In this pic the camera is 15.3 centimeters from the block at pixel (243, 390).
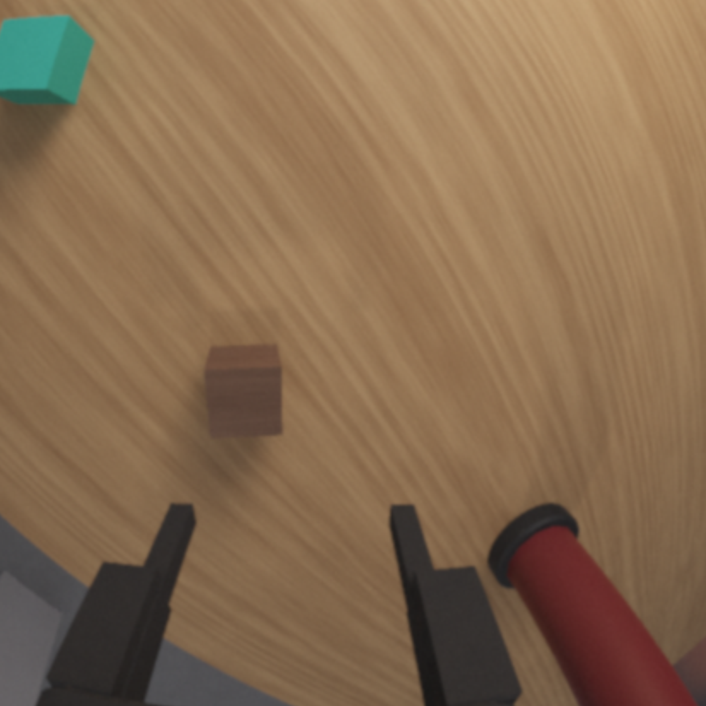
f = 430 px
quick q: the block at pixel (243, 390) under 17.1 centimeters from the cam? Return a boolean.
true
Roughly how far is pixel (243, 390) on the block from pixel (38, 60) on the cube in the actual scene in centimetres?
14.5 centimeters
